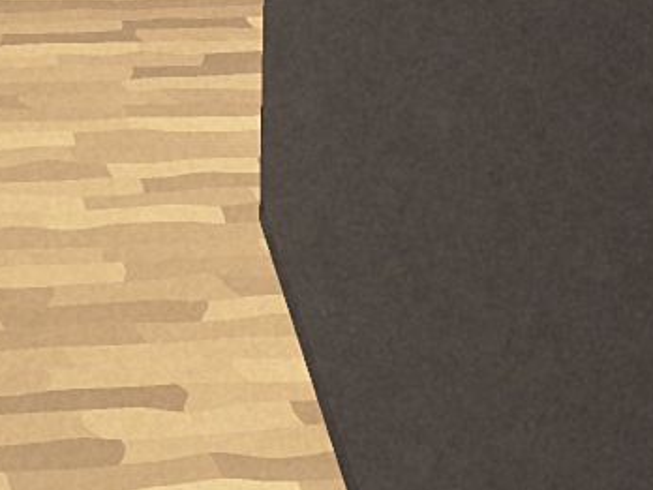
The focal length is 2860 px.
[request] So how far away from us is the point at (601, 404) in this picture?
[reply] 459 millimetres
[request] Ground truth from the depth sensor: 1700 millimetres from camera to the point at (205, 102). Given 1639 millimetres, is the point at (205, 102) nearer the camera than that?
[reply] no
